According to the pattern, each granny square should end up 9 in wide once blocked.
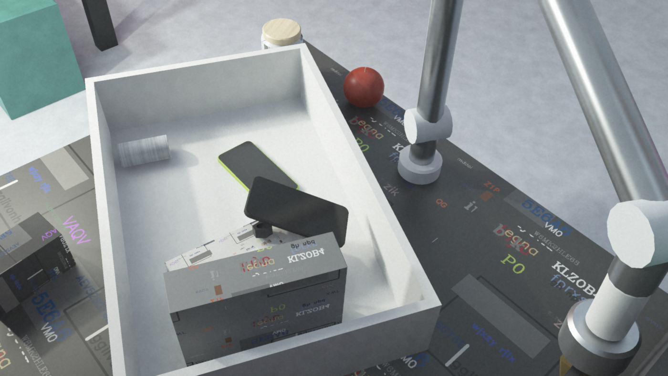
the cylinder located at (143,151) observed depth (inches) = 40.9
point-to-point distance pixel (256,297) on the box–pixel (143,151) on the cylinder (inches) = 17.7
